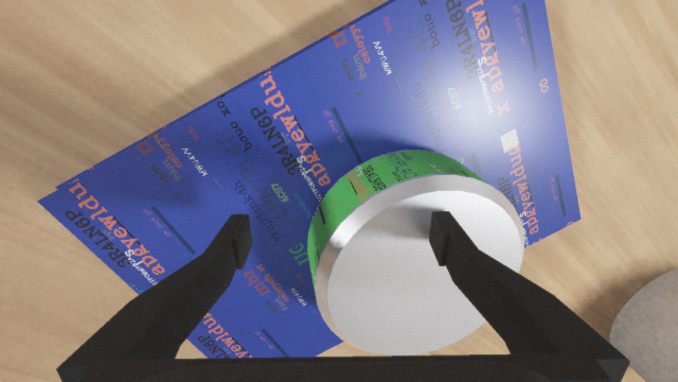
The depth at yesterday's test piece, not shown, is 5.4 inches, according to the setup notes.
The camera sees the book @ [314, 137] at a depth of 5 inches.
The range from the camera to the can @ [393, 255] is 5 inches.
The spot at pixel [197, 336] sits 7 inches from the camera.
